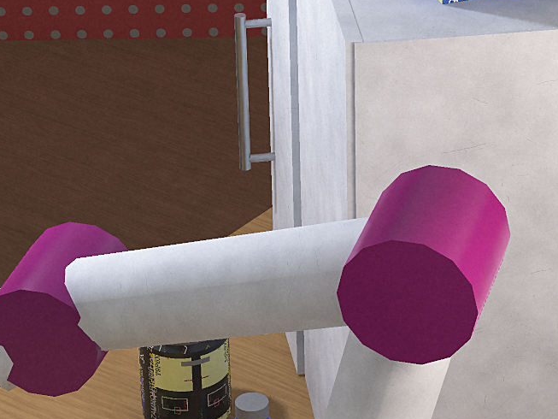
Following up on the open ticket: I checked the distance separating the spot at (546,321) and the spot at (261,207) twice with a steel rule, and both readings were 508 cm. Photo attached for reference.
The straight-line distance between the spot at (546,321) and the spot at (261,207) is 508 cm.
